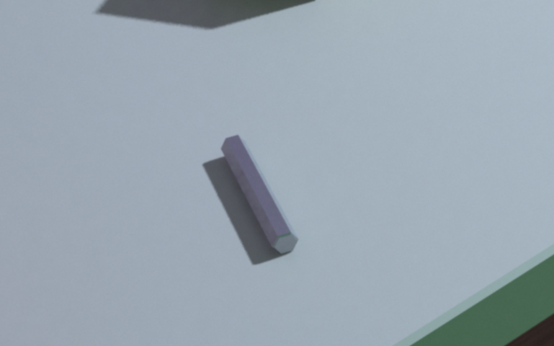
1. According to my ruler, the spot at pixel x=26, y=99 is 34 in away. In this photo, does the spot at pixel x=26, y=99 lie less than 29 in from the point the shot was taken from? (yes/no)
No.
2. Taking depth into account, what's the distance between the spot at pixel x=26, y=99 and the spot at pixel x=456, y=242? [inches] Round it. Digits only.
9
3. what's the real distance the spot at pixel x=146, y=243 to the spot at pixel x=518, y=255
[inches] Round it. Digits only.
6
